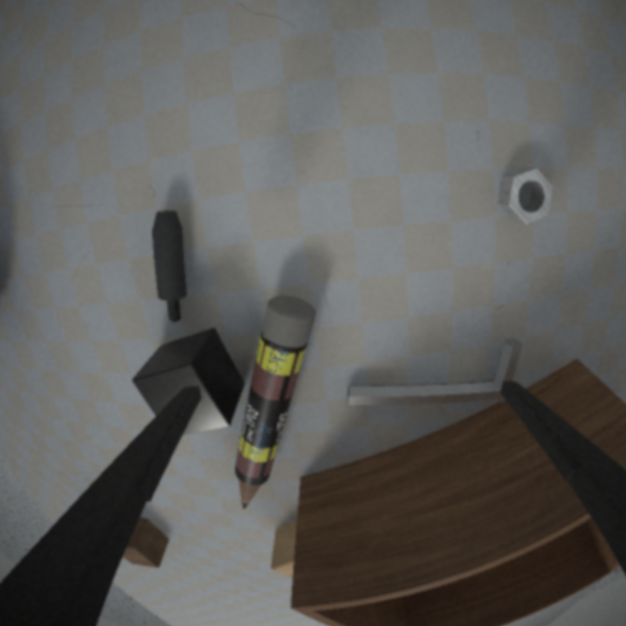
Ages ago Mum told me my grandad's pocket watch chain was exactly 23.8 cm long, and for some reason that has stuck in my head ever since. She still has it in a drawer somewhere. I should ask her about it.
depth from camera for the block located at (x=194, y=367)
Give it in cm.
11.9 cm
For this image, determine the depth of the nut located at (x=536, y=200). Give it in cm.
11.3 cm
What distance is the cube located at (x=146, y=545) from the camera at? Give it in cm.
20.3 cm
